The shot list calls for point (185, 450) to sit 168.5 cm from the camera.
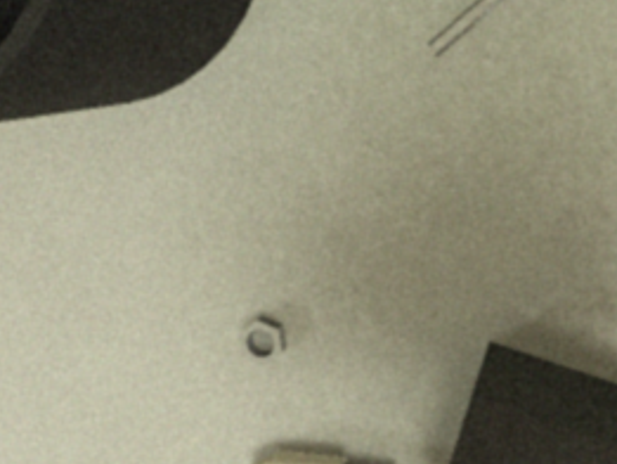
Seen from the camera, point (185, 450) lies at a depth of 26.6 cm.
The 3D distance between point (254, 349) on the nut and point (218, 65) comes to 6.7 cm.
